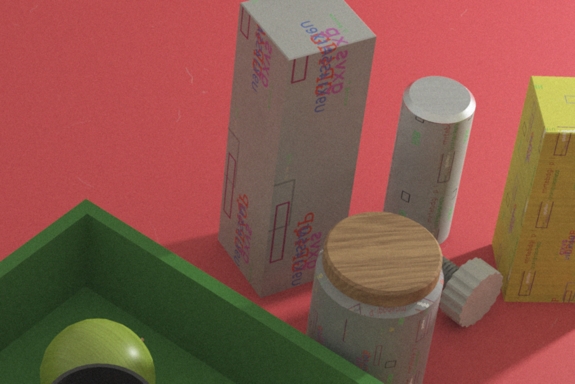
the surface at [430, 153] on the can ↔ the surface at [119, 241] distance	23.4 cm
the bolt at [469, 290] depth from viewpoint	130.9 cm
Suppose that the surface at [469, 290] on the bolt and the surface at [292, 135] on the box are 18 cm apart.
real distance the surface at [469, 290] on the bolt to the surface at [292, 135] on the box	18 cm
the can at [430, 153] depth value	132.4 cm
